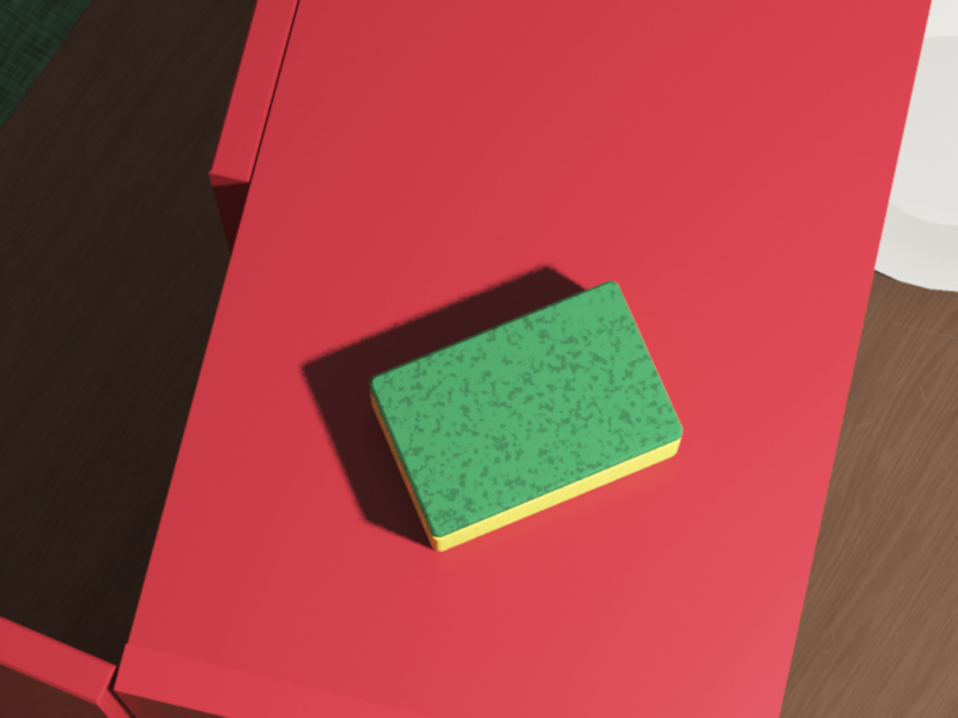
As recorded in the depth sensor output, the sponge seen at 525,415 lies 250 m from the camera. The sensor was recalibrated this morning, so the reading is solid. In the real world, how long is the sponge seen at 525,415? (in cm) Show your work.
250 m can't be right, so I'll go by the picture.
Distance ~ 97.4 cm
Edges: (399, 467), (651, 363)
Size in the image = sqrt((651 - 399)**2 + (467 - 363)**2) = 273 px
Focal length ~ 3030 px
True size = distance * size in the image / focal length = 97.4 * 273 / 3030 = 8.8 cm
